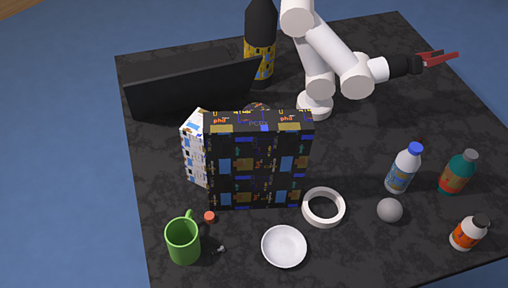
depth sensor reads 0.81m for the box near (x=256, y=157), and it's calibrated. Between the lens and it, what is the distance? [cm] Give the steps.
Distance from the camera = 81.0 cm, as given
There's nothing to calculate: the depth is 81.0 cm.
